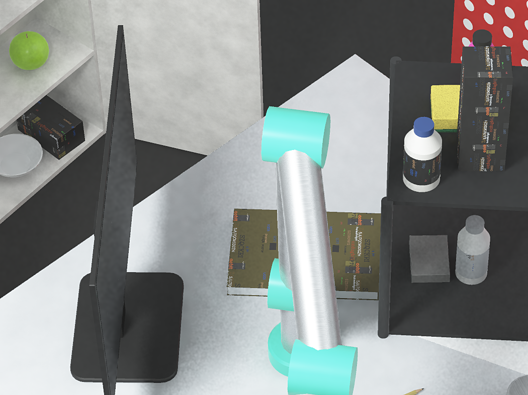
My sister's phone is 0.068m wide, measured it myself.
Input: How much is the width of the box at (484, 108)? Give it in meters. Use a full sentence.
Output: The box at (484, 108) has a width of 0.08m.
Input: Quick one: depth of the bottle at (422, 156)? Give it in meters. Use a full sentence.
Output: In camera coordinates, the bottle at (422, 156) has a depth of 3.14m.
